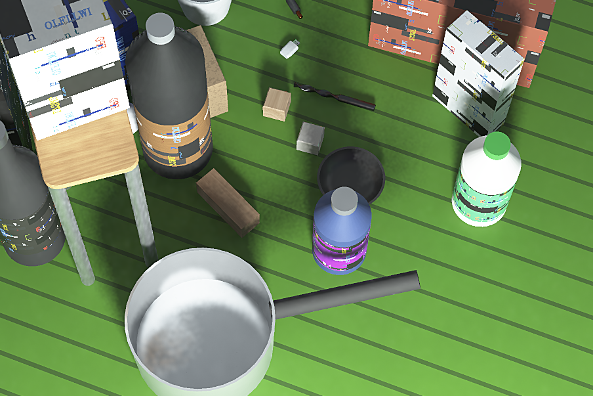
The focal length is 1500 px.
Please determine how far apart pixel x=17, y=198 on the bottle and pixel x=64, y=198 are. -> 10 cm
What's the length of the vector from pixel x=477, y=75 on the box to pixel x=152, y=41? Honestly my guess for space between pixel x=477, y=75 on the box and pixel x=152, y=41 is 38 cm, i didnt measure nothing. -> 41 cm
